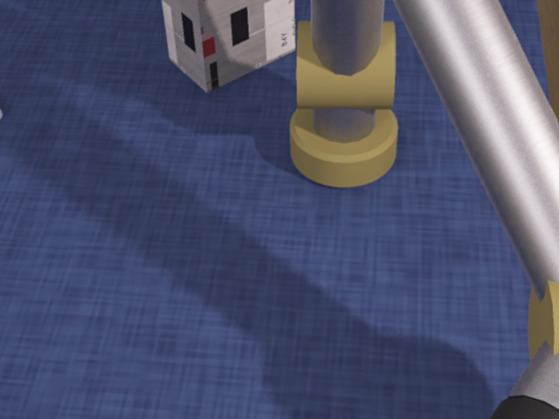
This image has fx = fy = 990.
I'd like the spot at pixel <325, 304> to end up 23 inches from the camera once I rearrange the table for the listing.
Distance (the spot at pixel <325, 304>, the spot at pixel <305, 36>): 7.8 inches
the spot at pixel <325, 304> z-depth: 28.2 inches
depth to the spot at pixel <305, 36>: 28.9 inches
